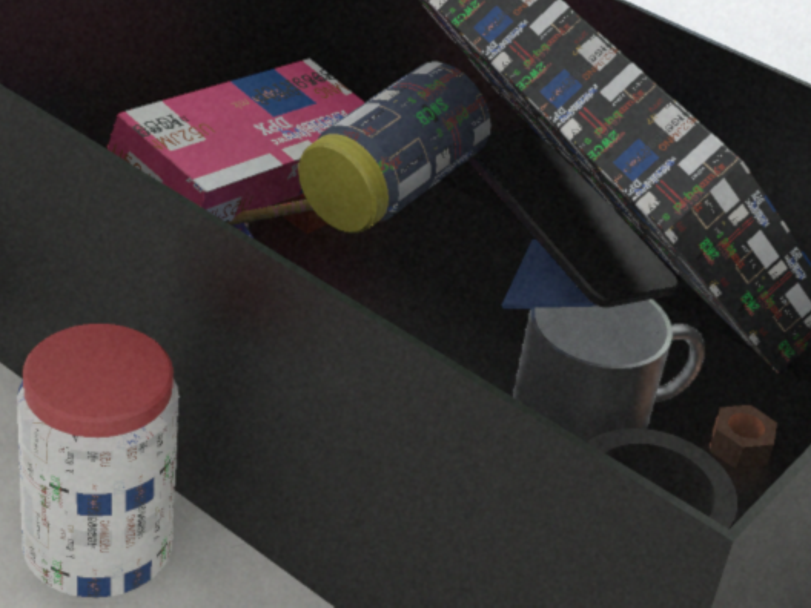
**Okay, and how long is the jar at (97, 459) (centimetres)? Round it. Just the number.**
16

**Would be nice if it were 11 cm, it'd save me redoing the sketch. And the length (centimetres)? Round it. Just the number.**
16

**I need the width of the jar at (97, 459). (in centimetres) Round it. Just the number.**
8

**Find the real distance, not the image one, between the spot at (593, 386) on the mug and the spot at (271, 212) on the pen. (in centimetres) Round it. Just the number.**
26

